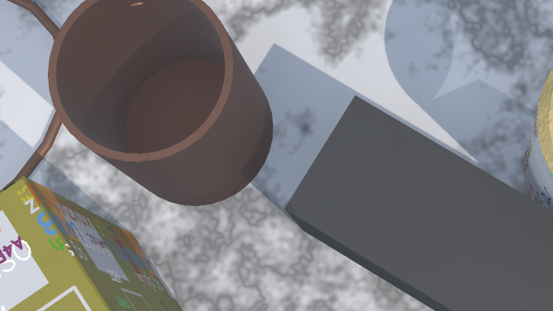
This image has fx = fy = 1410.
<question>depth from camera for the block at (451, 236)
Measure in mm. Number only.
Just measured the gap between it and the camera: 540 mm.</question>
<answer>540</answer>
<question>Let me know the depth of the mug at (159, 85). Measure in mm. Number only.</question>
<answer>633</answer>
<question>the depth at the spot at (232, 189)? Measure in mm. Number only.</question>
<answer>613</answer>
